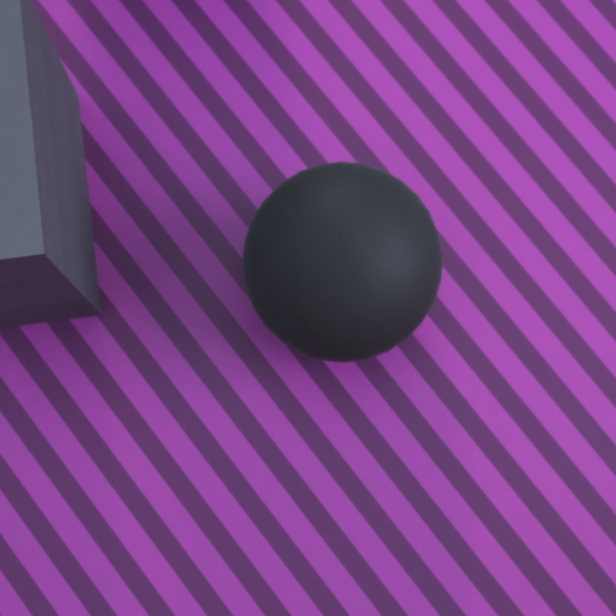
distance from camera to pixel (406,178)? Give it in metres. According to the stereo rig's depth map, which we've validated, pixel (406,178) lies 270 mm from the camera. 0.27 m.
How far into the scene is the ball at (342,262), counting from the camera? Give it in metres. 0.217 m.
